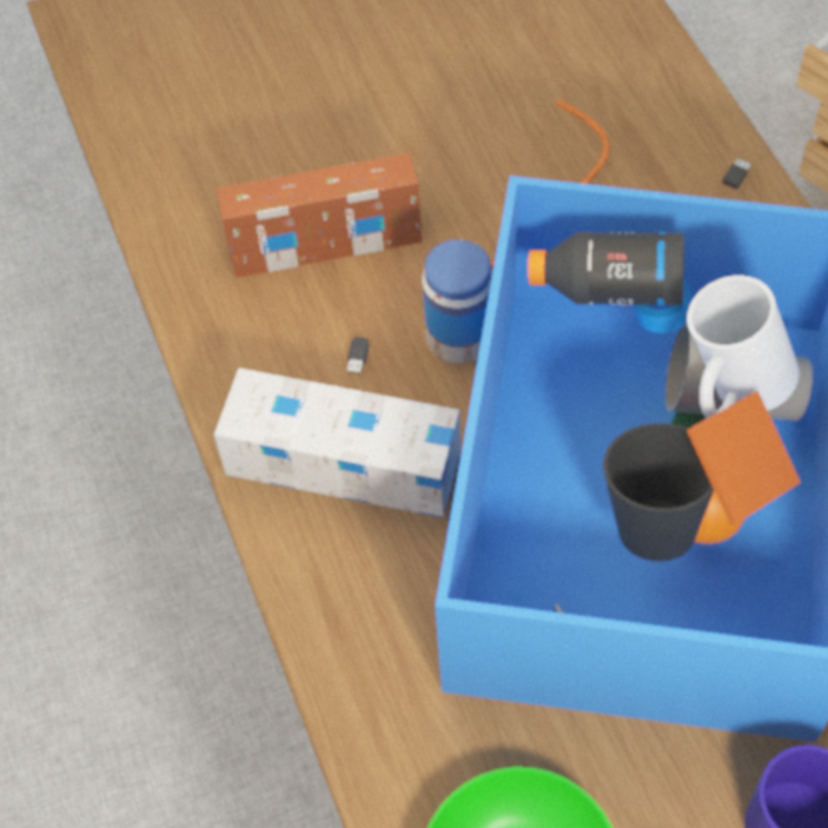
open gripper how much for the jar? 5.5 centimetres
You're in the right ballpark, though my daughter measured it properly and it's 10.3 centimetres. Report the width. 10.3 centimetres
